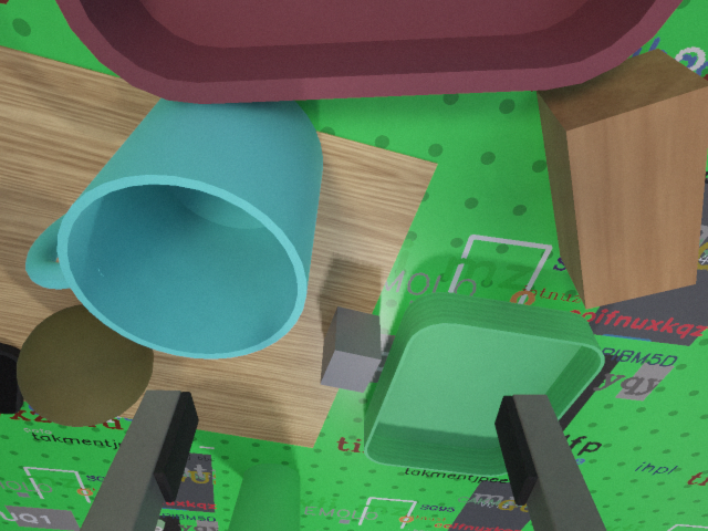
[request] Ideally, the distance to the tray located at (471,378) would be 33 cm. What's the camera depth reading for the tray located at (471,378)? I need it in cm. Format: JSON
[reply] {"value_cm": 32.5}
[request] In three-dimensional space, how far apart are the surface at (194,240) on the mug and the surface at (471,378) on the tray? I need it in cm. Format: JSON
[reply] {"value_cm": 20.1}
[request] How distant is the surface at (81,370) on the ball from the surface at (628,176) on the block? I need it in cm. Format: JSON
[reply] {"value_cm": 26}
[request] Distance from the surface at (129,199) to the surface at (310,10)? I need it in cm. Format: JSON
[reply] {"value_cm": 10.3}
